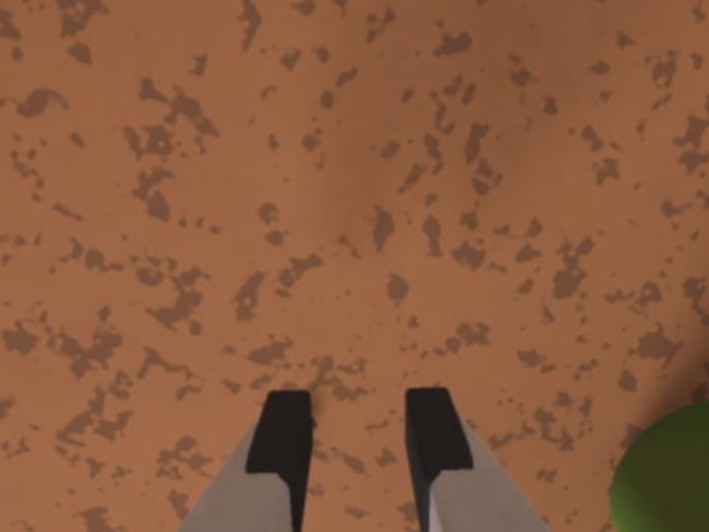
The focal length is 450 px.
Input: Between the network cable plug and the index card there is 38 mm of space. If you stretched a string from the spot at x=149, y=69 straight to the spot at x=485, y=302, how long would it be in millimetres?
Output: 94 mm
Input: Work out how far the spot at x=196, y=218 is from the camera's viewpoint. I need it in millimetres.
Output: 106 mm
